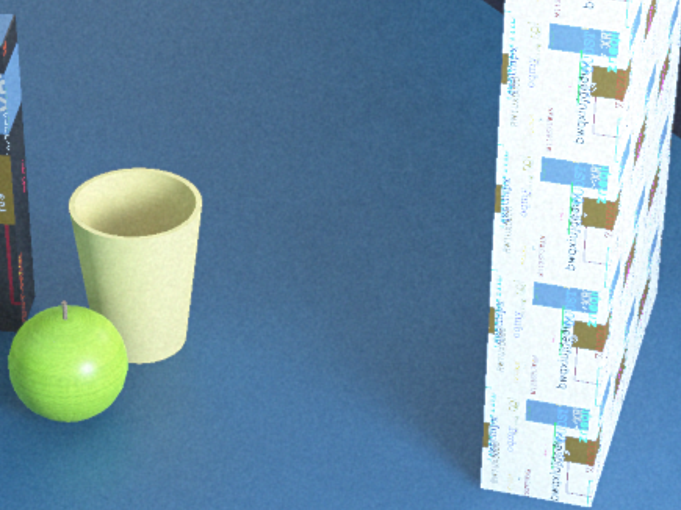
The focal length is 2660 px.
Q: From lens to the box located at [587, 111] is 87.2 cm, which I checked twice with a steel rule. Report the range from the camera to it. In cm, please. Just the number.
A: 87.2
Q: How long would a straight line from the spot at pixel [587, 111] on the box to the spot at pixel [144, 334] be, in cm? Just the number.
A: 23
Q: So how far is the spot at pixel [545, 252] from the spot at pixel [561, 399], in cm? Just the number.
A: 6.1
